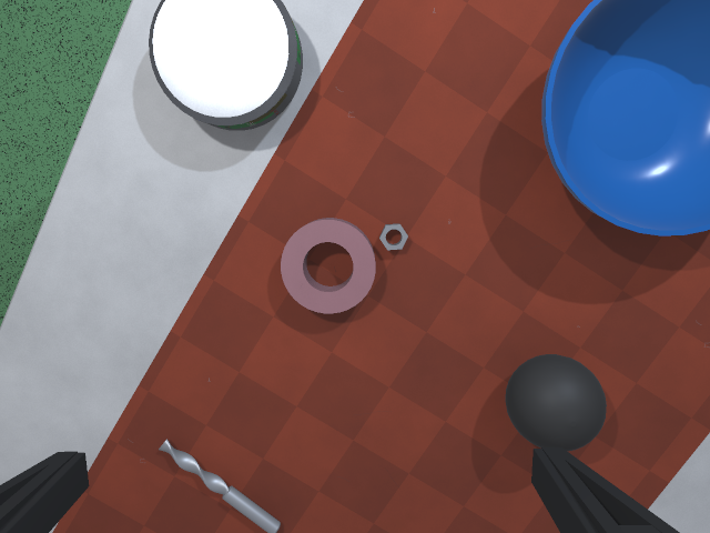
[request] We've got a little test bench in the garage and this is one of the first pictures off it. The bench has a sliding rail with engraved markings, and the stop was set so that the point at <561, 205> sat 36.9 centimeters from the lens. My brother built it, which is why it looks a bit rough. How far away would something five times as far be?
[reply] 184.5 centimeters
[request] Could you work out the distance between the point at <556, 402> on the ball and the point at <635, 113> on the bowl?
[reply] approx. 21 centimeters
